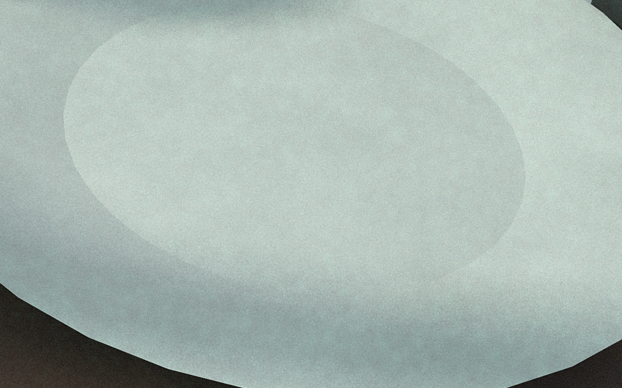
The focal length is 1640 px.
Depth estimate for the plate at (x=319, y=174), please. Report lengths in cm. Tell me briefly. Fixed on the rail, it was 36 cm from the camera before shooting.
The plate at (x=319, y=174) has a depth from the camera of 36 cm.

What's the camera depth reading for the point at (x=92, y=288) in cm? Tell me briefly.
Relative to the camera, the point at (x=92, y=288) sits at a depth of 31 cm.

